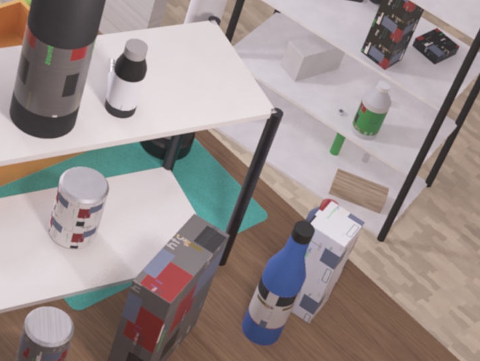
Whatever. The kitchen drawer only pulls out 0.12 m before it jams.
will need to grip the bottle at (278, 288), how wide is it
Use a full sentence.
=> The physical width of the bottle at (278, 288) comes out to 0.06 m.
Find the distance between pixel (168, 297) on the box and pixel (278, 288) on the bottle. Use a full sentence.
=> The 3D distance between pixel (168, 297) on the box and pixel (278, 288) on the bottle comes to 0.22 m.
